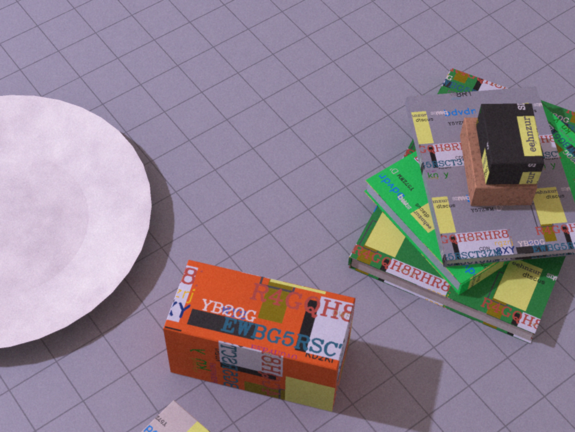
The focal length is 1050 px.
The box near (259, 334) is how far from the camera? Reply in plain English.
The box near (259, 334) sits about 76.3 centimeters away.
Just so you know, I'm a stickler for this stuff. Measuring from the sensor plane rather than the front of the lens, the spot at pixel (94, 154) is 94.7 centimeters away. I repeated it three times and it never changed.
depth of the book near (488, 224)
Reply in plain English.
The depth is 87.1 centimeters.
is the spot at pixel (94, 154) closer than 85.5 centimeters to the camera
No.
